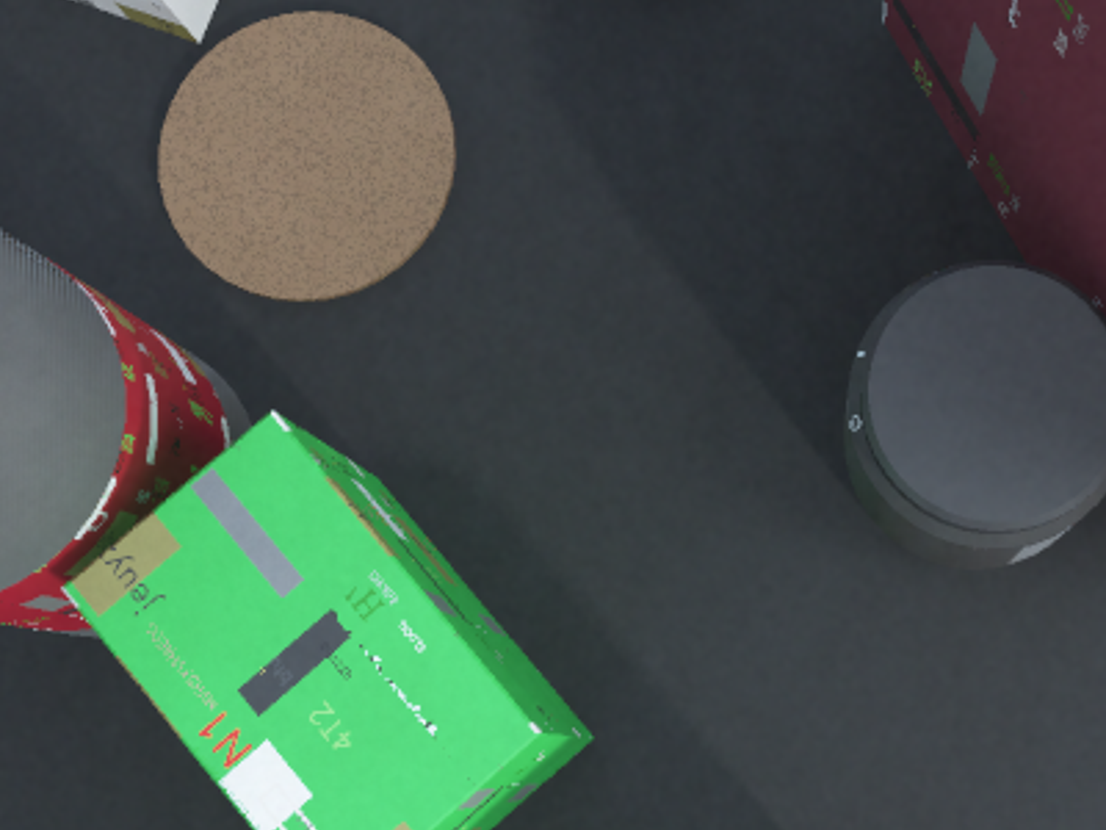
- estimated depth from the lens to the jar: 66cm
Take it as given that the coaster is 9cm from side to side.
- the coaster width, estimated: 9cm
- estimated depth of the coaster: 80cm
